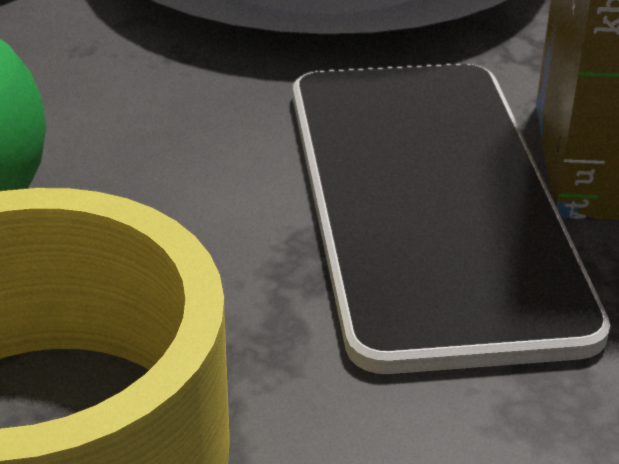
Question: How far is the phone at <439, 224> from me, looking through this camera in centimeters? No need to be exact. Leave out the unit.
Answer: 38

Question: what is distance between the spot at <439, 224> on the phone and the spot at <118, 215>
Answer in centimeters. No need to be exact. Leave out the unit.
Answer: 11

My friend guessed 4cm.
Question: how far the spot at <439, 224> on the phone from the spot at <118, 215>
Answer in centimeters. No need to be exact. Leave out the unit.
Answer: 11

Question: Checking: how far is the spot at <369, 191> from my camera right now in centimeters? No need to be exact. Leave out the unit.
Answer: 39

